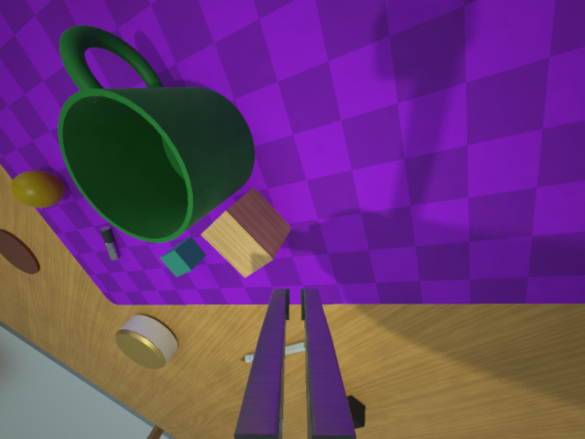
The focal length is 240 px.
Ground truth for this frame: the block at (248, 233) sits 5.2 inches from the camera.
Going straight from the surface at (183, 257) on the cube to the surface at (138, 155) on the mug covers 3.1 inches.
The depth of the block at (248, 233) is 5.2 inches.
